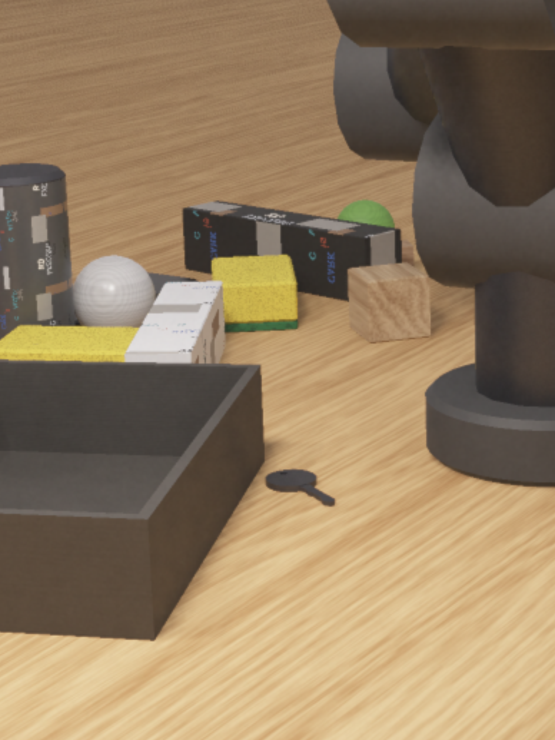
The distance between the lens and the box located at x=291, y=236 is 136 cm.
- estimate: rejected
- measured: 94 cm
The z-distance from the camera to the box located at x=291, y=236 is 94 cm.
